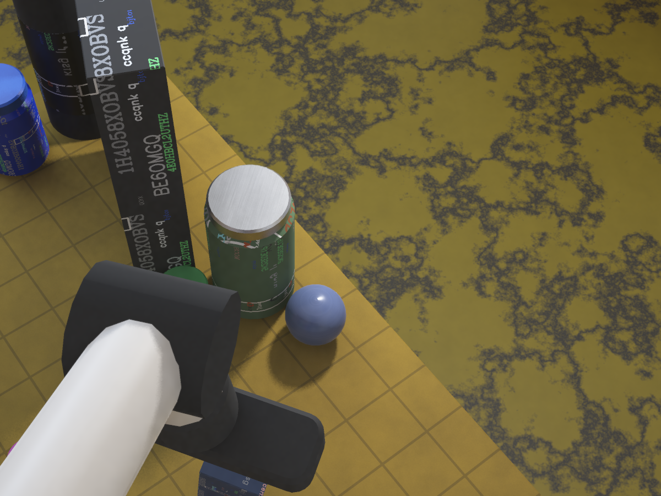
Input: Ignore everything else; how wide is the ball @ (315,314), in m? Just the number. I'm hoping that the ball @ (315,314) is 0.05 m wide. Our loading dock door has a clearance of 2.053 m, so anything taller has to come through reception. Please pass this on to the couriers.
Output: 0.054
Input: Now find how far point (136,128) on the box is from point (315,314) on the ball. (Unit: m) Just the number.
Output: 0.243
